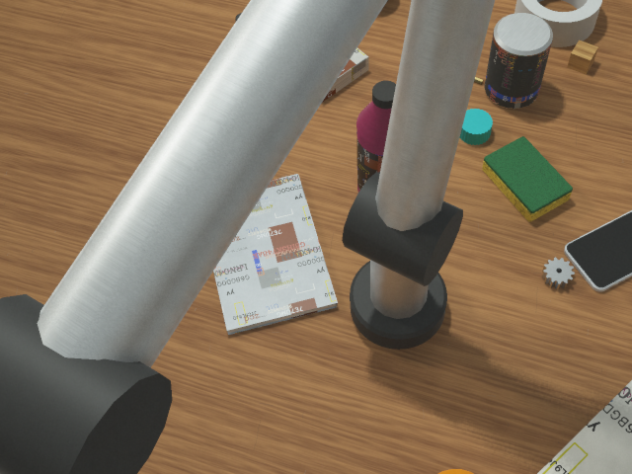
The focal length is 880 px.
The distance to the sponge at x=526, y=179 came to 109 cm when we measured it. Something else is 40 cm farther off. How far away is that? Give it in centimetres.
149 cm
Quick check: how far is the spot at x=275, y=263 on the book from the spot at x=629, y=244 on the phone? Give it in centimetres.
42.7 cm
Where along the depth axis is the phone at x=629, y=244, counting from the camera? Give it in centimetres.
105.5 cm
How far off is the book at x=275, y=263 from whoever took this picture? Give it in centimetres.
106.1 cm
